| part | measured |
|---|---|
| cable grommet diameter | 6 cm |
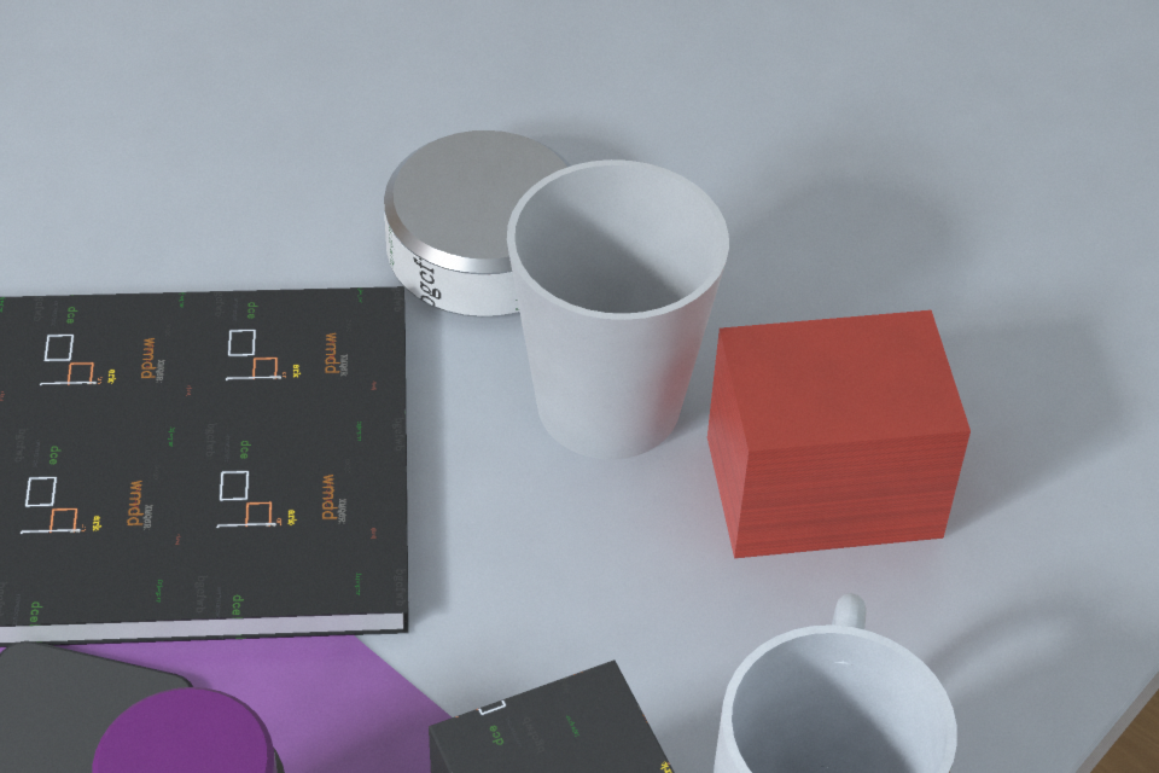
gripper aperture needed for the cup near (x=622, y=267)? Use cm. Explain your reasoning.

Depth ≈ 81.8 cm
Edge pixels: (513, 278), (702, 335)
Apparent span = √((702 - 513)² + (335 - 278)²) = 197 px
Focal length ≈ 2190 px
Real span = depth · apparent span / focal length = 81.8 · 197 / 2190 = 7.4 cm
